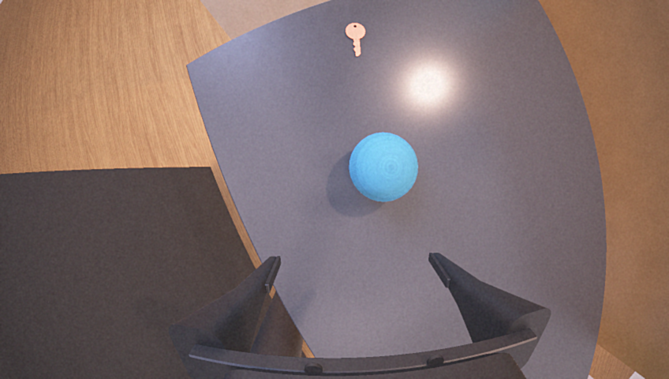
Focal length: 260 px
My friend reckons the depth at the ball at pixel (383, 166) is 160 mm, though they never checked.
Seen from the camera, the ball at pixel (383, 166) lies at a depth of 220 mm.
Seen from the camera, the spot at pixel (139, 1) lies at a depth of 939 mm.
